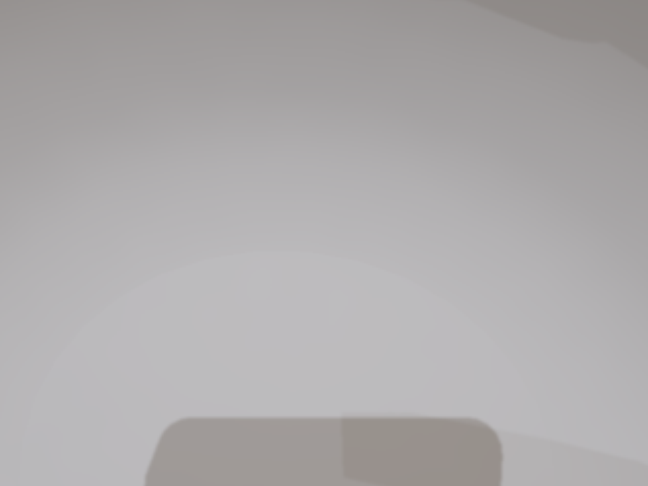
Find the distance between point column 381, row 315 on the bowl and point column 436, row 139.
roughly 2.9 centimeters
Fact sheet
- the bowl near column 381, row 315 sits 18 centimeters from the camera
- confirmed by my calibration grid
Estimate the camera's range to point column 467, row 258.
That's 17.5 centimeters.
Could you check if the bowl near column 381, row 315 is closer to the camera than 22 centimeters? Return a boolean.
True
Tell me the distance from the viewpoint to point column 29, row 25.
The camera is 14.8 centimeters from point column 29, row 25.
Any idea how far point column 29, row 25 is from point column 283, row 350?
I get 6.3 centimeters.
